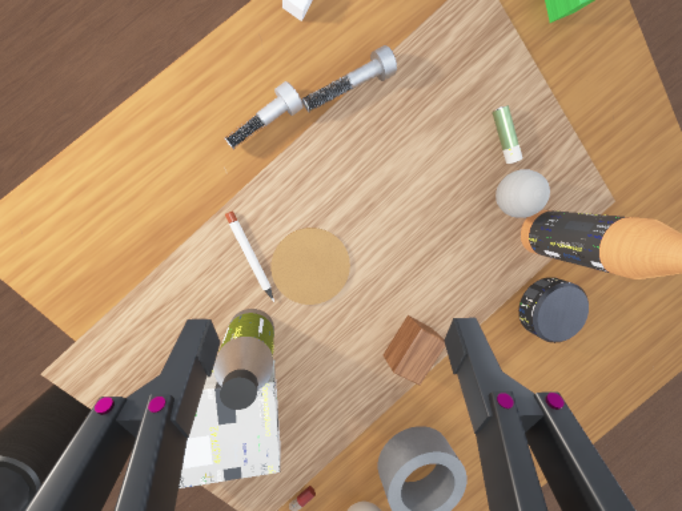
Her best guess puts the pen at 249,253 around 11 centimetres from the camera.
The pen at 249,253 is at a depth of 37.4 centimetres.
